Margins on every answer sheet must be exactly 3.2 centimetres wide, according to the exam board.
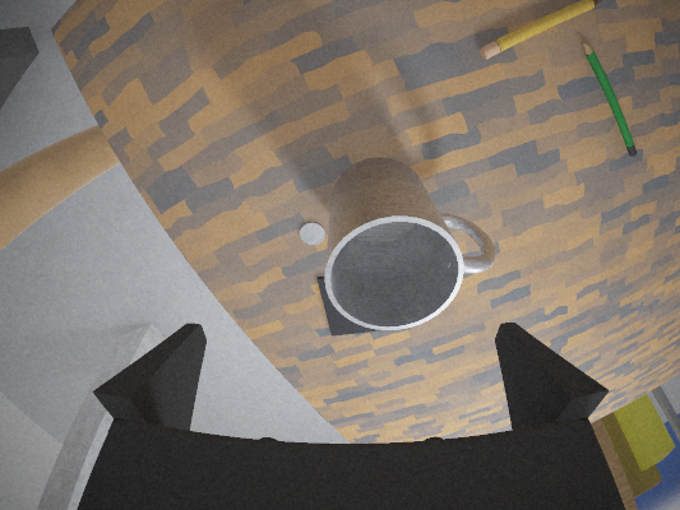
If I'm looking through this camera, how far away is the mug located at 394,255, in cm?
25.7 centimetres.
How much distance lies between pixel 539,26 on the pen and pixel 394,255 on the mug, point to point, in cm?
Approximately 21 centimetres.
